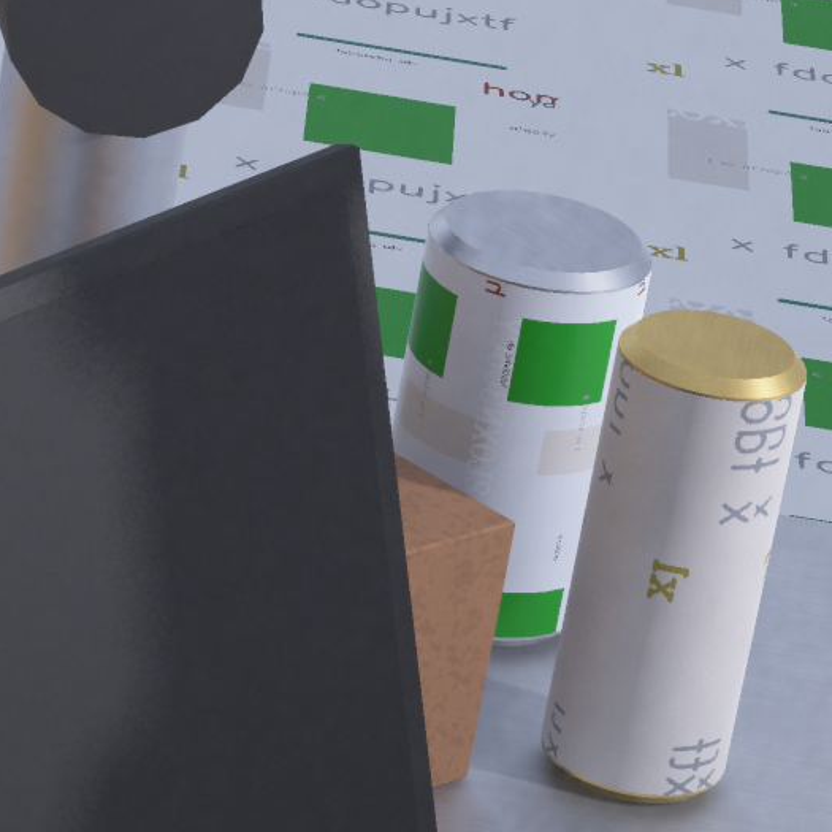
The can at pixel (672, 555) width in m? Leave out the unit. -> 0.05
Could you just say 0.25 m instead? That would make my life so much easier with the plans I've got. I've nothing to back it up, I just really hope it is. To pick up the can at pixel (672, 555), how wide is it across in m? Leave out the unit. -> 0.05
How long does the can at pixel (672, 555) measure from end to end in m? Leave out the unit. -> 0.14
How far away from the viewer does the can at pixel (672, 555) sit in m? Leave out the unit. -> 1.86
